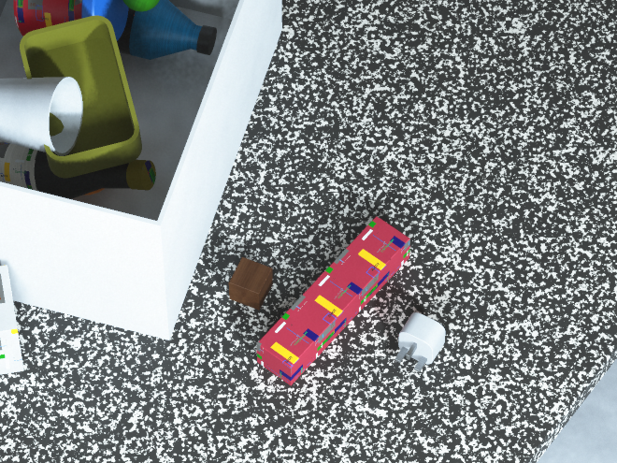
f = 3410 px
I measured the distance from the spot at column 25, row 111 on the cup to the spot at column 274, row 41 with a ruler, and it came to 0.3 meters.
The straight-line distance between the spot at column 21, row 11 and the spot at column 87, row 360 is 0.3 meters.
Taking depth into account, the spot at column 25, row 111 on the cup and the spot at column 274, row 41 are 0.3 meters apart.
